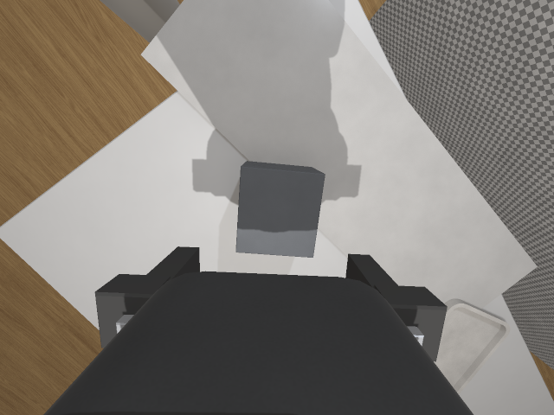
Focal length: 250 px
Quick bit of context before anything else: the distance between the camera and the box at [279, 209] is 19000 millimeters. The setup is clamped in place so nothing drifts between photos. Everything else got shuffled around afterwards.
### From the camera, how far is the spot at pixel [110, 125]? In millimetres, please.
1080 millimeters

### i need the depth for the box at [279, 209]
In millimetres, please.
19000 millimeters can't be right. It looks like about 266 millimeters.

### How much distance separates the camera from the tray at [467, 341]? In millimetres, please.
420 millimeters

